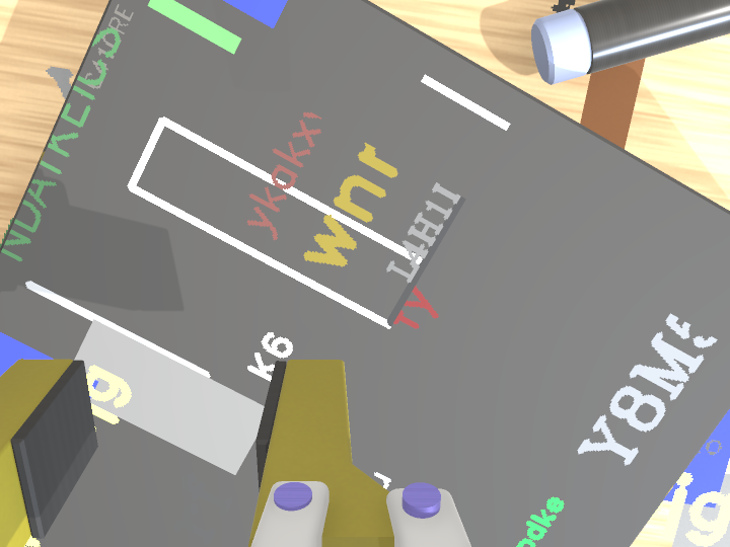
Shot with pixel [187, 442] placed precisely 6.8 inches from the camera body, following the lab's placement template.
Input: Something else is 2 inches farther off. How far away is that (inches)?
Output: 8.8
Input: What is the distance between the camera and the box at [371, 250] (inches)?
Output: 6.3
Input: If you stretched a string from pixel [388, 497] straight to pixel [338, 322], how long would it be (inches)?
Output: 3.1
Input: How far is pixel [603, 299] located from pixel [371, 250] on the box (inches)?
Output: 2.1
